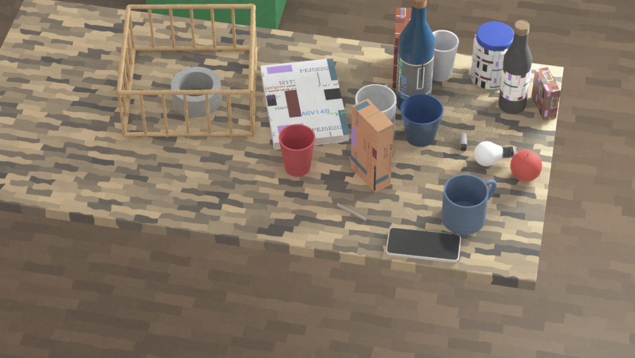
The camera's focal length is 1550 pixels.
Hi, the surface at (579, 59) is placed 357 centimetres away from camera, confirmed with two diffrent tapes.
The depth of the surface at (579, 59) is 357 centimetres.
